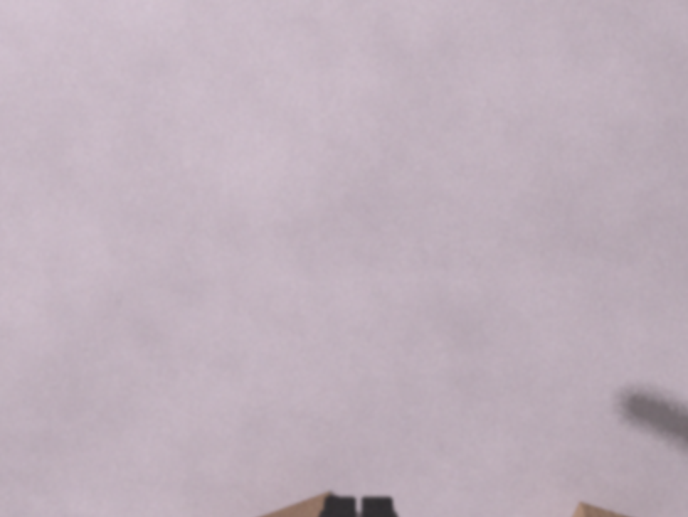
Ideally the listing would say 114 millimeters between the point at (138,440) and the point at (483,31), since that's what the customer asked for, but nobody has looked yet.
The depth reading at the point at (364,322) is 258 millimeters.
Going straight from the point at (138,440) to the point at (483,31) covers 218 millimeters.
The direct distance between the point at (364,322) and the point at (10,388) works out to 156 millimeters.
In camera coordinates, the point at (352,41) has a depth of 224 millimeters.
